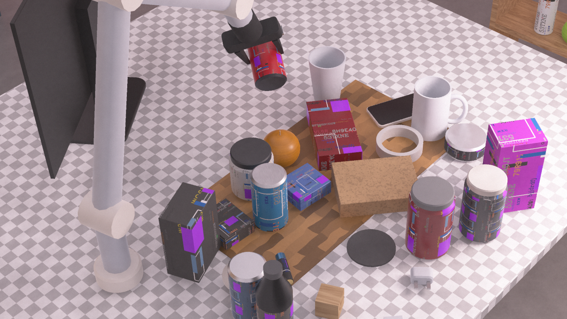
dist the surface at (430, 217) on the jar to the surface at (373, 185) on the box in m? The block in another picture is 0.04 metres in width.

0.19

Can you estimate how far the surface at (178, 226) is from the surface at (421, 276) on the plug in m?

0.43

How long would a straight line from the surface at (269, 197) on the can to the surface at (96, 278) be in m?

0.34

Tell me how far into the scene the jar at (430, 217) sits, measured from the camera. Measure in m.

1.67

